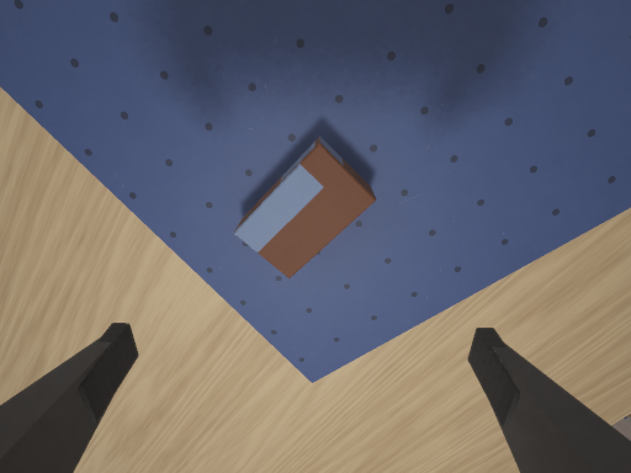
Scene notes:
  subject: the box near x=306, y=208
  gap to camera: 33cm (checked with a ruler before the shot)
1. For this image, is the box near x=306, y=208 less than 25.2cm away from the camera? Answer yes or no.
No
